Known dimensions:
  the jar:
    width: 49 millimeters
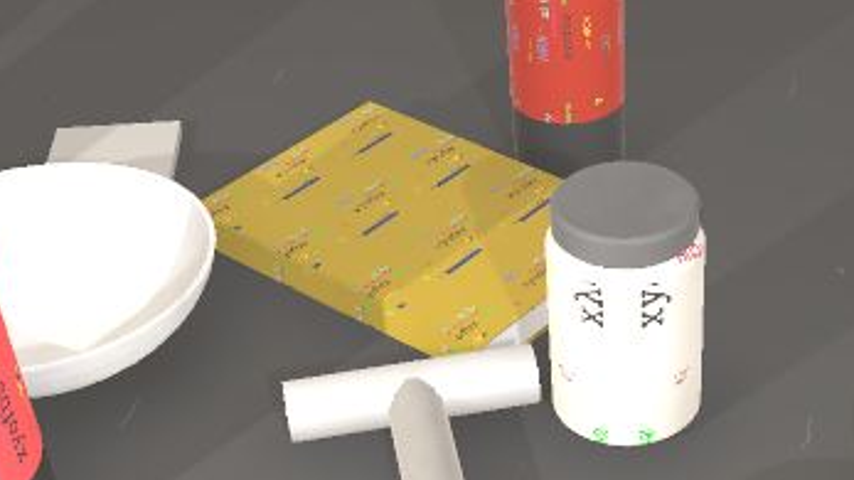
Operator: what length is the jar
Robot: 94 millimeters.
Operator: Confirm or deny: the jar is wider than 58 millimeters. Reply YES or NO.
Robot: NO.
